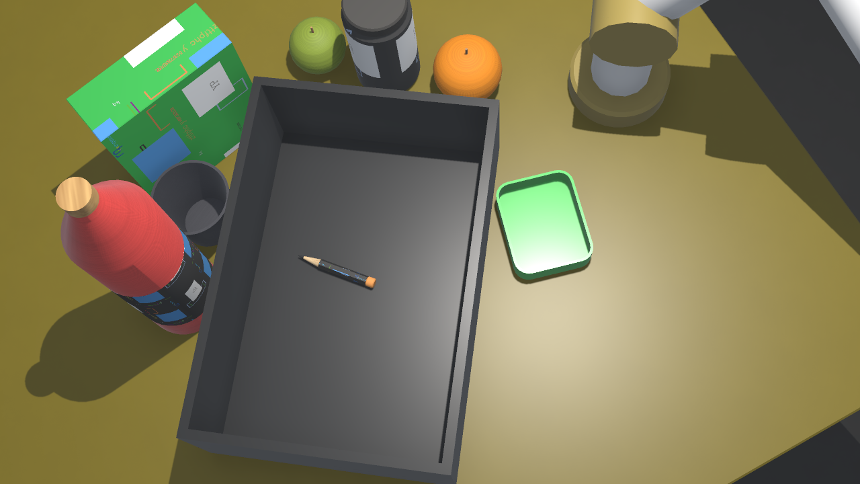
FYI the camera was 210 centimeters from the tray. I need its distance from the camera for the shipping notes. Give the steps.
Distance from the camera = 210.0 cm (given)
Answer: 210.0 cm
